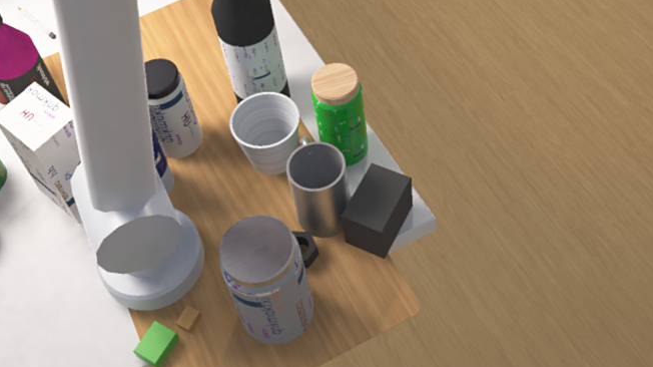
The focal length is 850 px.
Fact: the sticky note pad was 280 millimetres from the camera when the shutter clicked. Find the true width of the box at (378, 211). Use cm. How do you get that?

Distance from the camera ≈ 101.2 cm
Opposite edges: (353, 196), (402, 223)
Size in pixels = √((402 - 353)² + (223 - 196)²) = 56 px
Real size = distance from the camera · size in pixels / focal length = 101.2 · 56 / 850 = 6.7 cm
